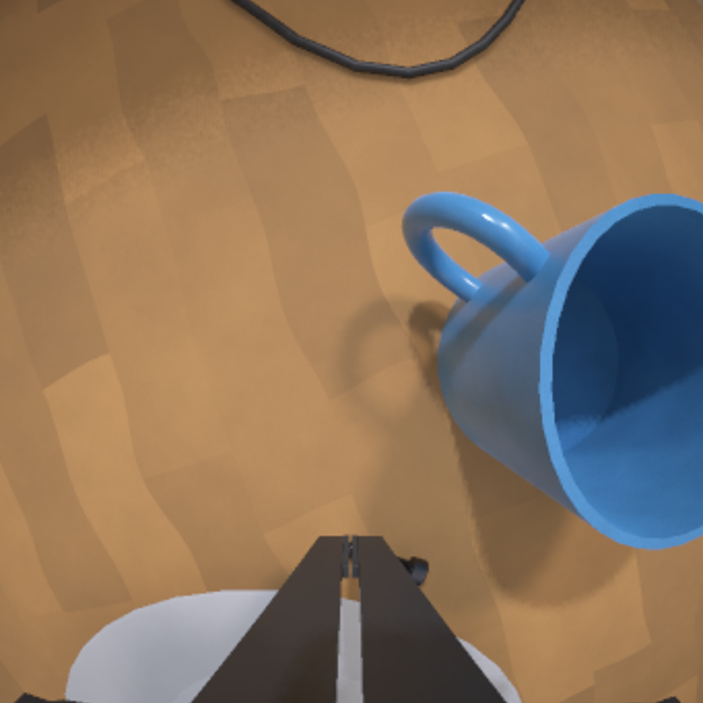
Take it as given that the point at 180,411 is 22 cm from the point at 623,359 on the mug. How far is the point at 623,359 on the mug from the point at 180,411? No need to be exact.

Taking depth into account, the point at 623,359 on the mug and the point at 180,411 are 22 cm apart.

